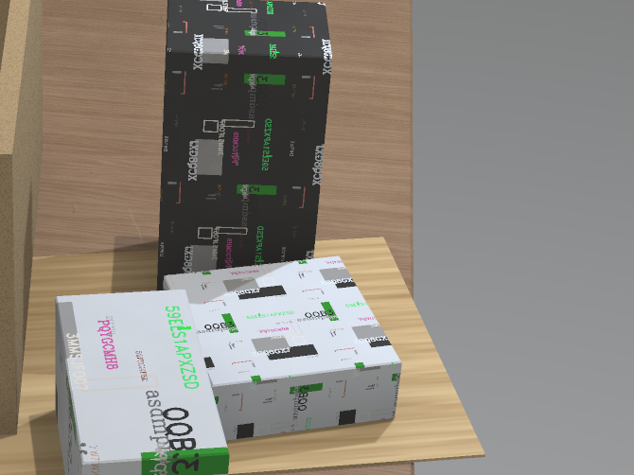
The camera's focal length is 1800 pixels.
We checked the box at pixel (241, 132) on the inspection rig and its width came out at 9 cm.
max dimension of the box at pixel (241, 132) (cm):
15.3
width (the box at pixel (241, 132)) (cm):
9
